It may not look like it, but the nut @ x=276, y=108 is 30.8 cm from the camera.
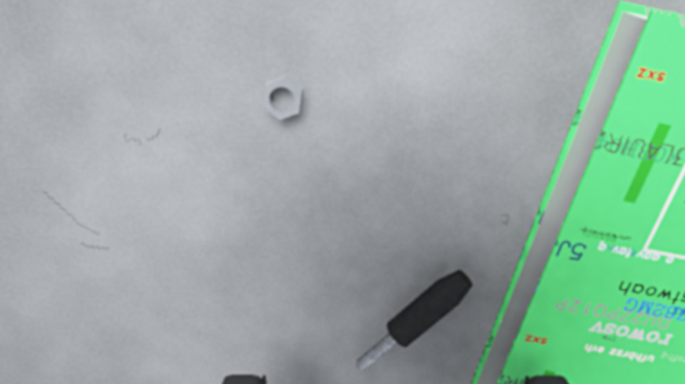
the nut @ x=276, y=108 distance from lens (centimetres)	30.8
